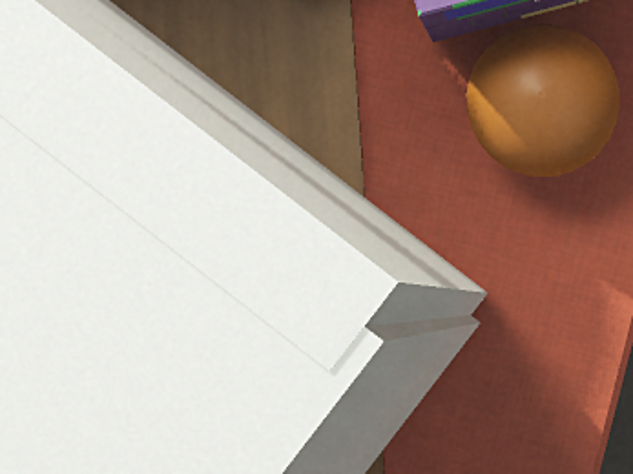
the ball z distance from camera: 718 mm.
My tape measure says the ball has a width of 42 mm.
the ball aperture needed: 42 mm.
